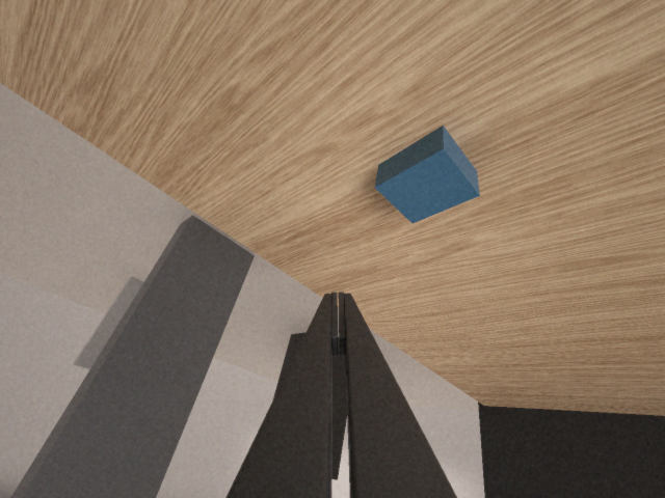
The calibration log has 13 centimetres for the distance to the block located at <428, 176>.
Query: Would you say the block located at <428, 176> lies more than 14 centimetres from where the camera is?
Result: No
